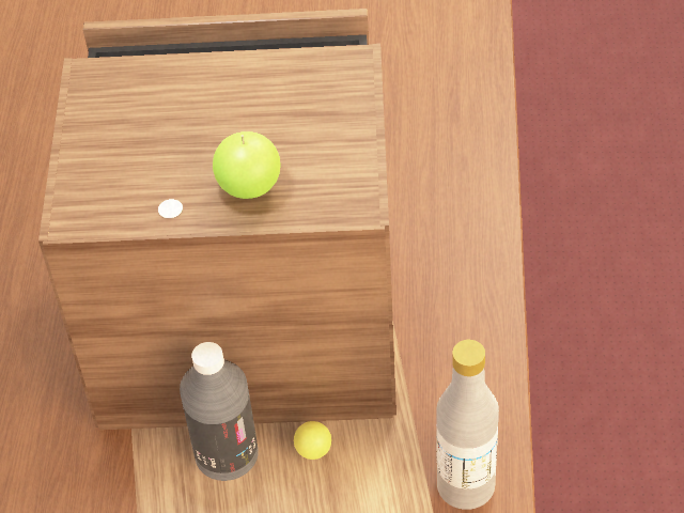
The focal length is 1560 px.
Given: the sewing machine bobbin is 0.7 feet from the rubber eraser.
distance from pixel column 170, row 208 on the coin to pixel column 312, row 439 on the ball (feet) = 1
